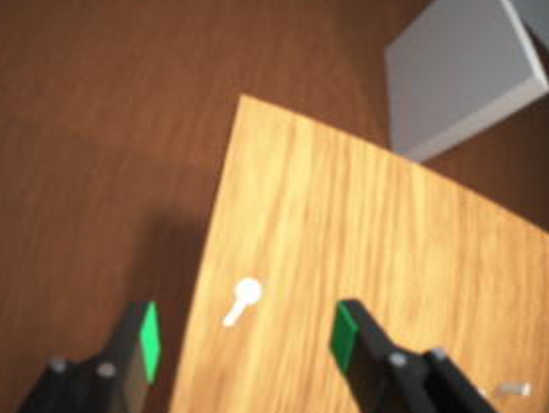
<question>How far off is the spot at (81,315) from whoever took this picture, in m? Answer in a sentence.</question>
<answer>It's 0.836 m away.</answer>
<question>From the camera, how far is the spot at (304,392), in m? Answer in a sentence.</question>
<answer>It's about 0.353 m away.</answer>
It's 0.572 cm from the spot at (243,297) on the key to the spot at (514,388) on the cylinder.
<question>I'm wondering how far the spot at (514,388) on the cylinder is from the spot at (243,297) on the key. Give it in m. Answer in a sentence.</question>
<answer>Roughly 0.572 m. The 0.572 cm figure must have the wrong number or unit.</answer>
